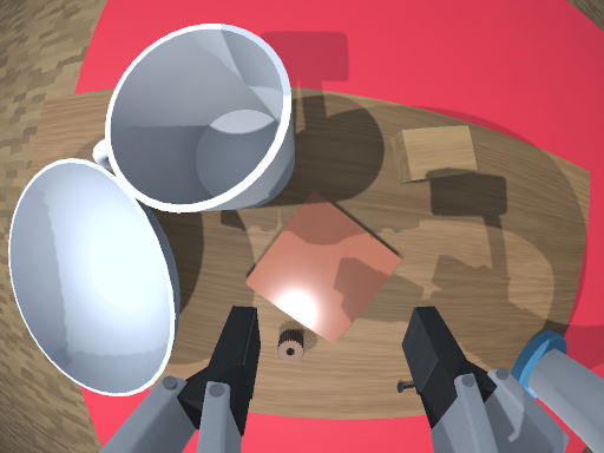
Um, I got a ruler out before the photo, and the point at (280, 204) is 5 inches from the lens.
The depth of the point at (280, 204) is 5 inches.
